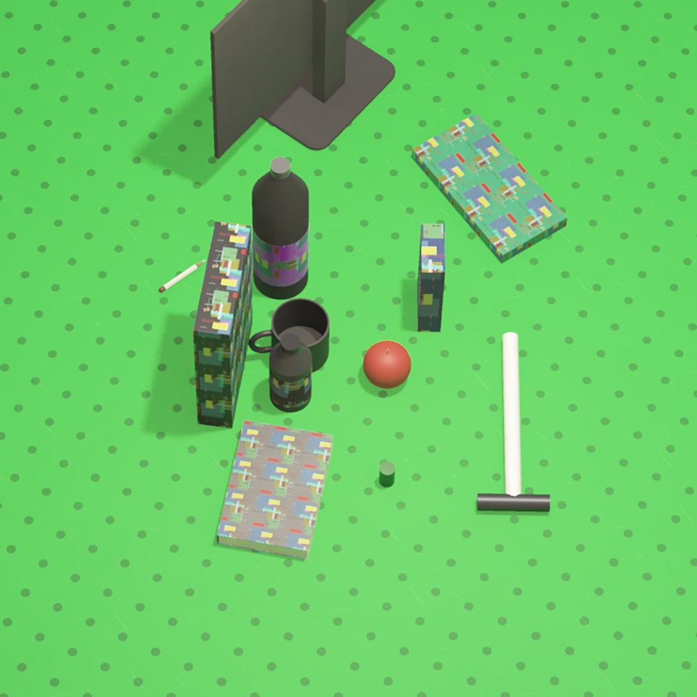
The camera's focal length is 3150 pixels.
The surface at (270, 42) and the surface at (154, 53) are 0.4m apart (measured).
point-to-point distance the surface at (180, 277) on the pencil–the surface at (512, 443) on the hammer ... 0.6m.
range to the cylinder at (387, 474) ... 5.1m.
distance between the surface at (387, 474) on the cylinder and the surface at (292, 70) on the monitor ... 0.8m.
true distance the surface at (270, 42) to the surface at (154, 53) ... 0.4m.
